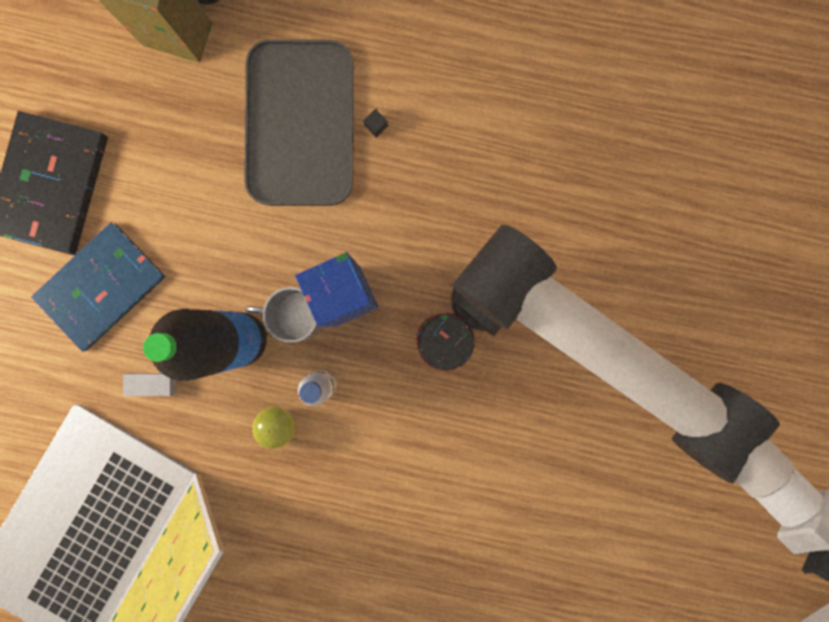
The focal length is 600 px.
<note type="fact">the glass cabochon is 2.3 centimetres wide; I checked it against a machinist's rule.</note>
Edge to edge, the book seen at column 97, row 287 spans 12.1 centimetres.
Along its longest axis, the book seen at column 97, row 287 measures 17.7 centimetres.
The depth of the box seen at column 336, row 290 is 74.7 centimetres.
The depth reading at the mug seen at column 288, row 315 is 95 centimetres.
